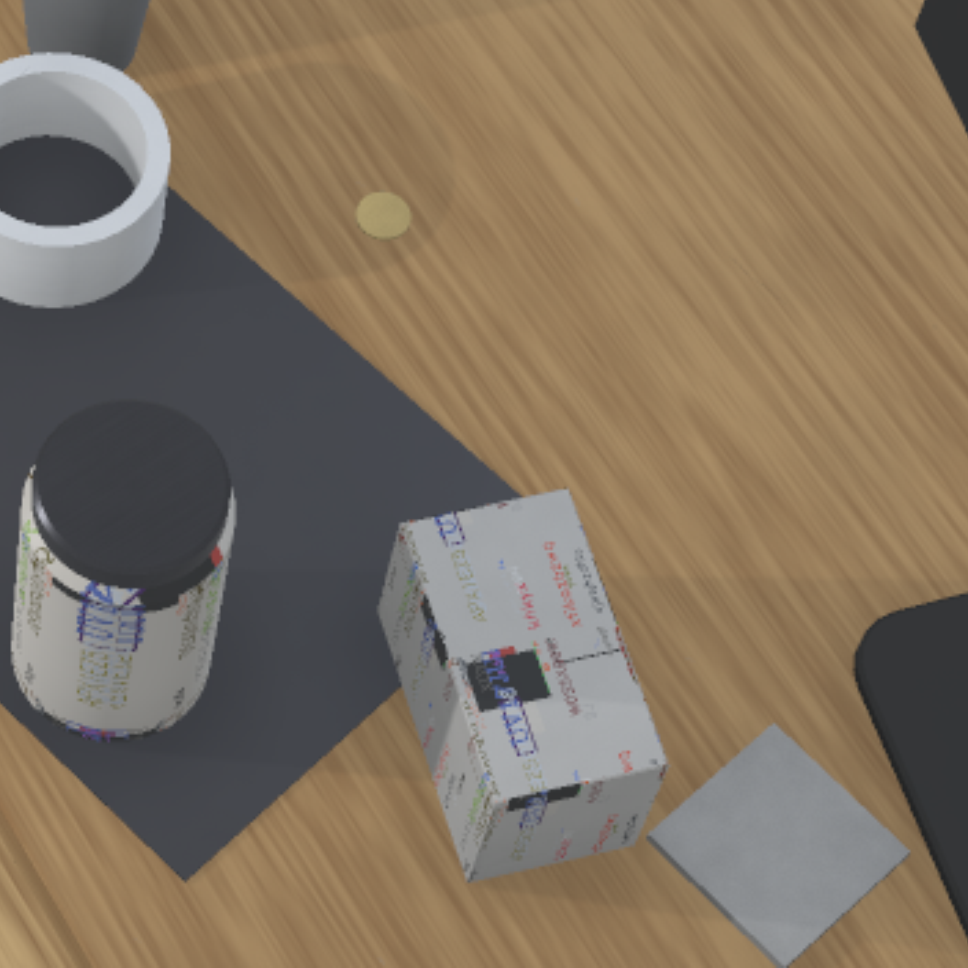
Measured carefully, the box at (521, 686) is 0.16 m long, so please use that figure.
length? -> The span of the box at (521, 686) along its longest direction is 0.16 m.
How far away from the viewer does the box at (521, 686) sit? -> The box at (521, 686) is at a depth of 1.65 m.
